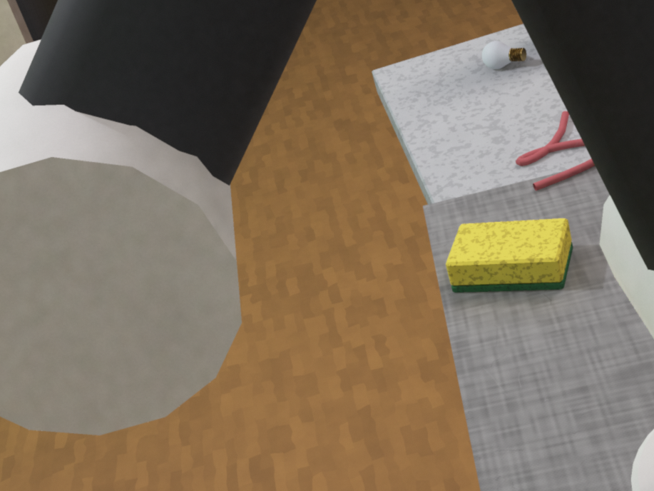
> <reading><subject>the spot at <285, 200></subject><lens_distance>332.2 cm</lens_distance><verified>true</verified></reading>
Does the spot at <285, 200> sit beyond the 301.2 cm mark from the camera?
yes
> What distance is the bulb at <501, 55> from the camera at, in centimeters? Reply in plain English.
It's 145.8 cm away.
